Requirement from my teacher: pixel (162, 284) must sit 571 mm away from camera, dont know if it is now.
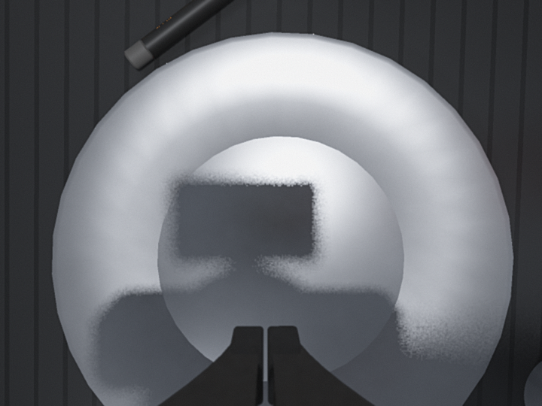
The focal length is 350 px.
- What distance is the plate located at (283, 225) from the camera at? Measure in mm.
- About 208 millimetres
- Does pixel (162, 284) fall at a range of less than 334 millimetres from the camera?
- Yes
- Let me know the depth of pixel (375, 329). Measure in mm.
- About 209 millimetres
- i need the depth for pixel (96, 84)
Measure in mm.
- About 211 millimetres
